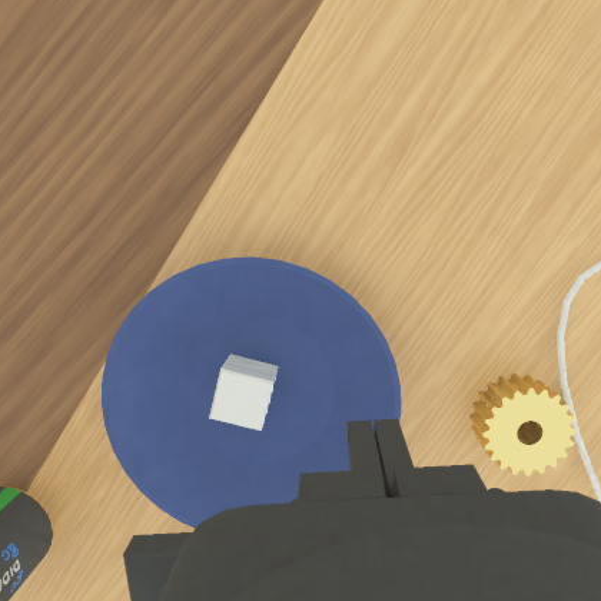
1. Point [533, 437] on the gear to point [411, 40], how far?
20.5 centimetres
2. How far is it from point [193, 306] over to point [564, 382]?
19.7 centimetres
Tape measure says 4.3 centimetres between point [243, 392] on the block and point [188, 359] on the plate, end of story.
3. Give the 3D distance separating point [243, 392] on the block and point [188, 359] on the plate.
4.3 centimetres
